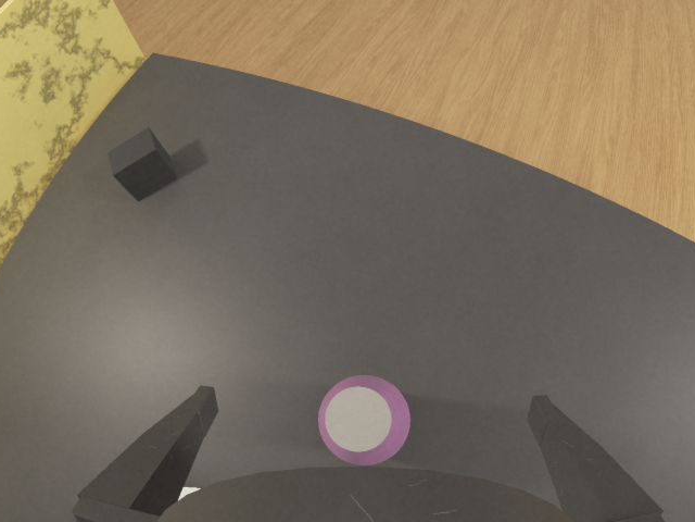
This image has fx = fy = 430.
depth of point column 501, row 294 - 0.344 m
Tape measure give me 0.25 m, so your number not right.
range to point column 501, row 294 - 0.25 m
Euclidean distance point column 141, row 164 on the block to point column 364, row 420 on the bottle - 0.236 m
